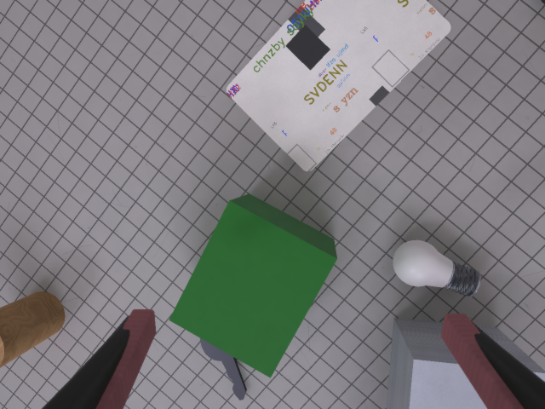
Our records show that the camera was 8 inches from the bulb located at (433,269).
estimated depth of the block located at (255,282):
7 inches
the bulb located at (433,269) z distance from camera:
8 inches
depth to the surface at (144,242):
10 inches
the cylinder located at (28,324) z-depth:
9 inches
